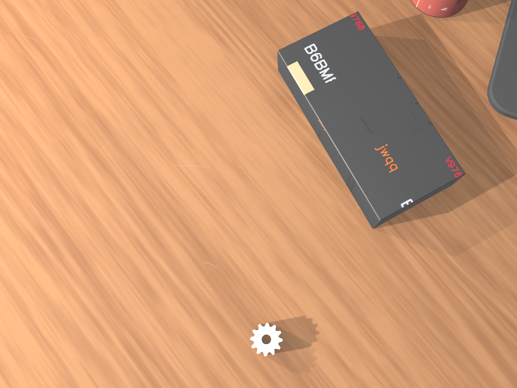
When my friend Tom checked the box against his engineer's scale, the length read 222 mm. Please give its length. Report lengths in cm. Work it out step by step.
True size ~ 22.2 cm (from the question)
Answer: 22.2 cm
